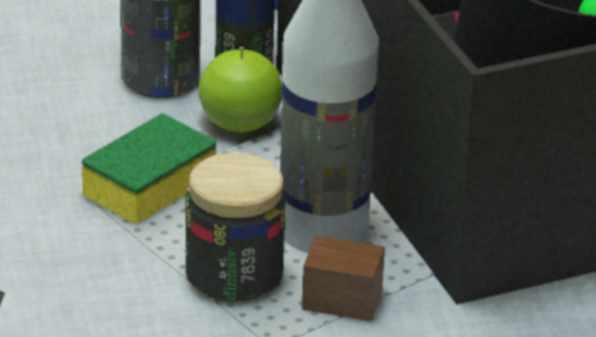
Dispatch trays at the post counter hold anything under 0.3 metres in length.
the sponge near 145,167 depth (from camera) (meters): 2.5
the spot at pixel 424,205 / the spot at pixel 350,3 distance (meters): 0.2
